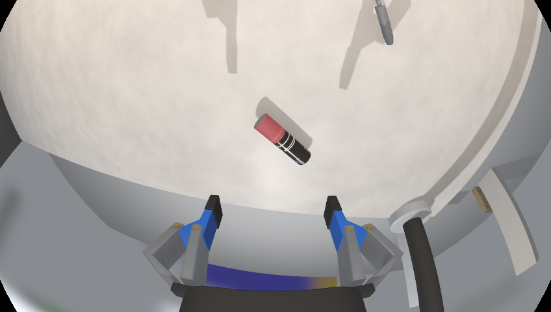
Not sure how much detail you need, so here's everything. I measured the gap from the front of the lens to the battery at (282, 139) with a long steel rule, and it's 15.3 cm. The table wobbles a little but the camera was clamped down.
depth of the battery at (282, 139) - 15.3 cm
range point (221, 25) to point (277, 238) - 199.1 cm
